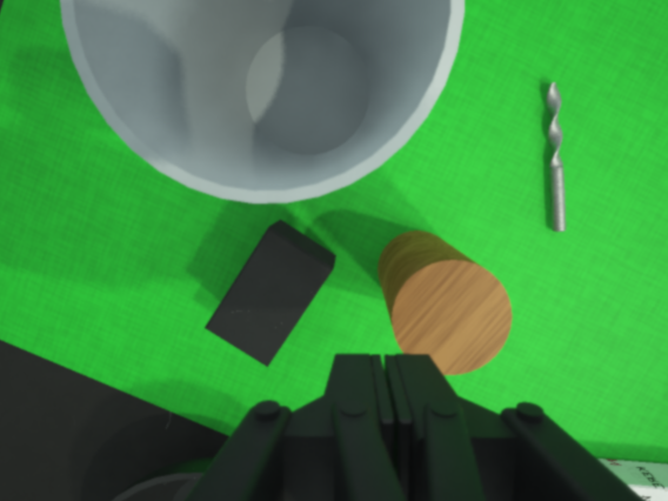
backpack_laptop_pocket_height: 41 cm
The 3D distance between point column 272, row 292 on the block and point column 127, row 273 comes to 9 cm.
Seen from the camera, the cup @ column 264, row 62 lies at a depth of 19 cm.
